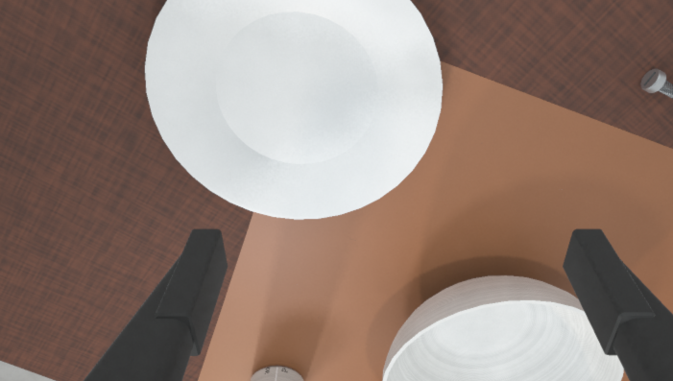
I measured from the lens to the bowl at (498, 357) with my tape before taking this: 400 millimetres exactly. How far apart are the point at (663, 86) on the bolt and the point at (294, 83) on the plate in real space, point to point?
201 millimetres.

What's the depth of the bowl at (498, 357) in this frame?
400 millimetres.

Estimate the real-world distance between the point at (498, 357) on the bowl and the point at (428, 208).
154 millimetres.

